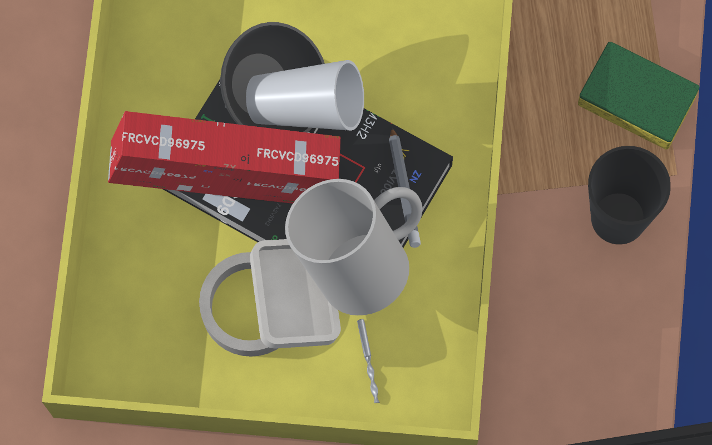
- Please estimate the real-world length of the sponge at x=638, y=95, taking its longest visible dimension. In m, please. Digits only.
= 0.1
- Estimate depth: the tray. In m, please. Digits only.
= 2.2
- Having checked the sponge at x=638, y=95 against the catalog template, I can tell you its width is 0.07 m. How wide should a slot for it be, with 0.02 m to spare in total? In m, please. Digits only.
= 0.09
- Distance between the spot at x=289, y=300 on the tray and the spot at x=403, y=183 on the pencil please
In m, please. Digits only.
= 0.15
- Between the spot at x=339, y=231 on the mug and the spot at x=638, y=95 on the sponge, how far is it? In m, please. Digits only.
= 0.33
